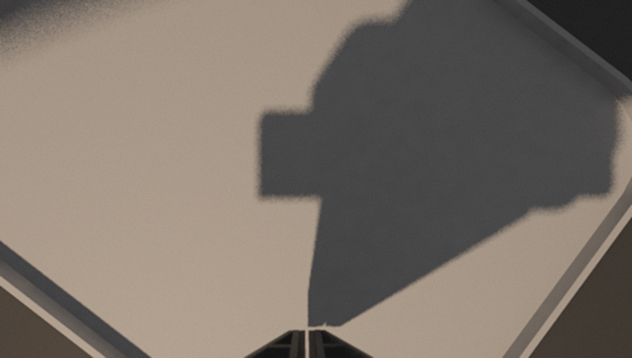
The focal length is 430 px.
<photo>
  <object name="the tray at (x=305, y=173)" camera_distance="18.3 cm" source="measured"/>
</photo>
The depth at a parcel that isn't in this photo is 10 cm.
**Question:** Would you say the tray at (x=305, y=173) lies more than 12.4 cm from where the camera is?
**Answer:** Yes

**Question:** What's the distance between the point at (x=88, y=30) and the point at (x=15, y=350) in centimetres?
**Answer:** Roughly 14 cm

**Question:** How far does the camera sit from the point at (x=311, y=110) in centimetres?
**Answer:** Roughly 18.4 cm

